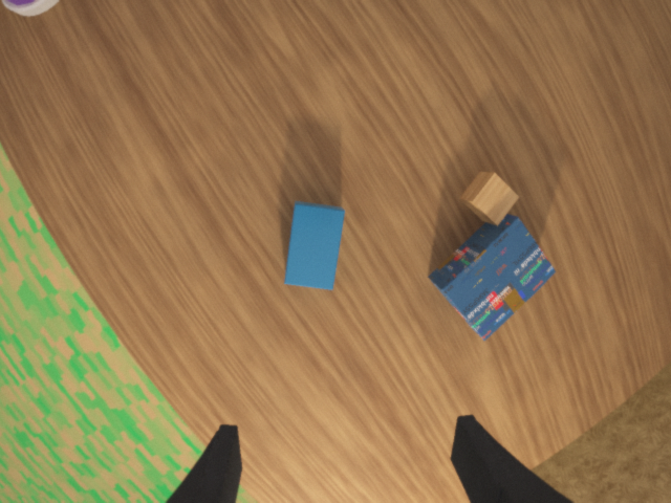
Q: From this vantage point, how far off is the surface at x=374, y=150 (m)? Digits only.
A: 0.378
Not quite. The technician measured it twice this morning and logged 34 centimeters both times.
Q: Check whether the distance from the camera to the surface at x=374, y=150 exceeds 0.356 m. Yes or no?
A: no
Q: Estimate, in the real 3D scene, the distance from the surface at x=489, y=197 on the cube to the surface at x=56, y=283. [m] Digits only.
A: 1.279
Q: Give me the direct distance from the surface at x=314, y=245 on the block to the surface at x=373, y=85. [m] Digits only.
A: 0.137
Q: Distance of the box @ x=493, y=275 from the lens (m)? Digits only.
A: 0.325
